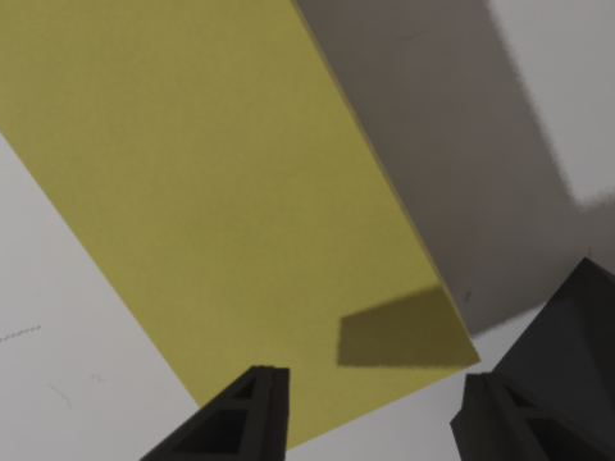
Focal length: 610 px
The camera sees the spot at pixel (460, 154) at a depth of 5 inches.
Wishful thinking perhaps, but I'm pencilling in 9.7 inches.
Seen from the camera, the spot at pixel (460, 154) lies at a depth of 5 inches.
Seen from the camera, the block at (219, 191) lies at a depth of 4 inches.
